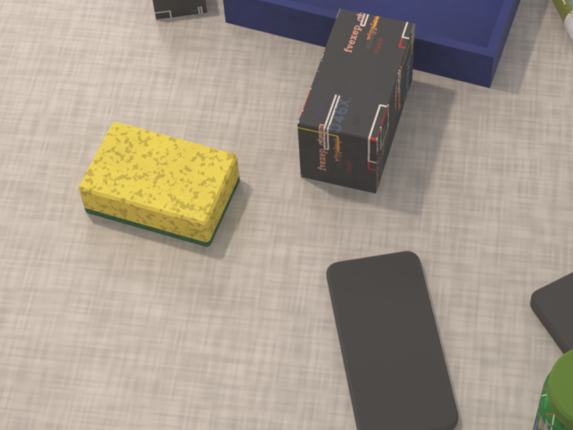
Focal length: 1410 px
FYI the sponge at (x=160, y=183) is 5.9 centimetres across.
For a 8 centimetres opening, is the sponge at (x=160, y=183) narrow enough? Yes.
